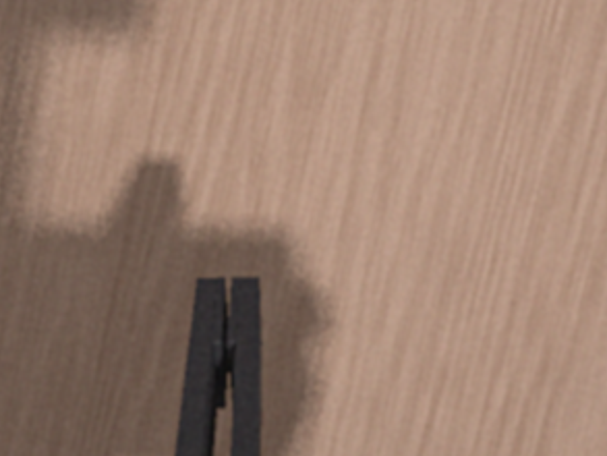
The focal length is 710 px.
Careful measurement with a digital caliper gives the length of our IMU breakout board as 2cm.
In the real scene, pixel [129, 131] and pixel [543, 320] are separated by 15.8cm, point to point.
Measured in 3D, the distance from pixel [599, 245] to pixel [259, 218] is 11.4cm.
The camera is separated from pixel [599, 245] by 24.1cm.
